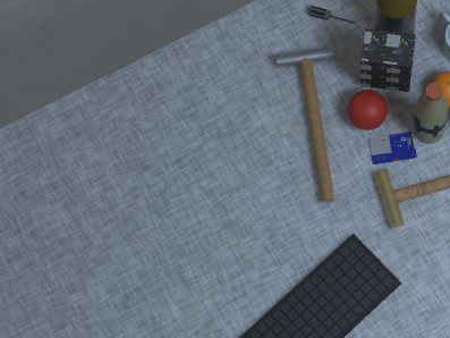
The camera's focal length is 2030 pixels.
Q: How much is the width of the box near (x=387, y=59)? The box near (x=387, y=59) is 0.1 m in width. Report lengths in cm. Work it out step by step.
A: Physical size ~ 10.0 cm (as stated)
Answer: 10.0 cm
